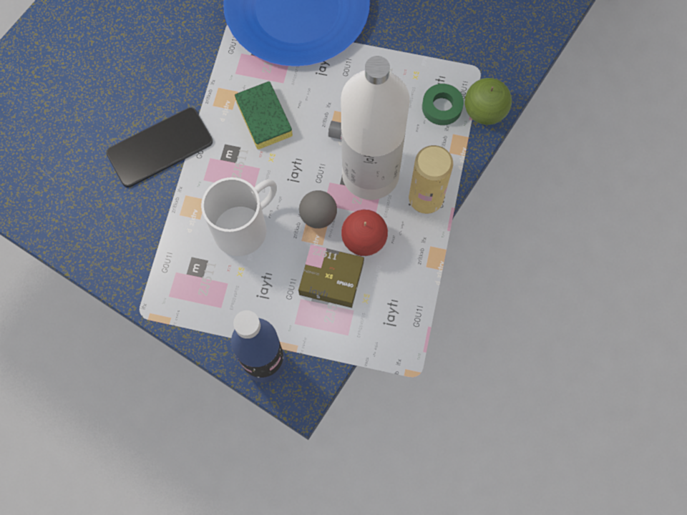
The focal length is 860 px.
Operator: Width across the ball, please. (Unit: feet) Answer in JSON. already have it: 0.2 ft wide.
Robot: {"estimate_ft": 0.2}
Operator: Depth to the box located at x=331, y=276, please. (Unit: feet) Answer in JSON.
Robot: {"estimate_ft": 4.6}
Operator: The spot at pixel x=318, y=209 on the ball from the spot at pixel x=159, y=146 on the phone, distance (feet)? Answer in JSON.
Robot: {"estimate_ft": 1}
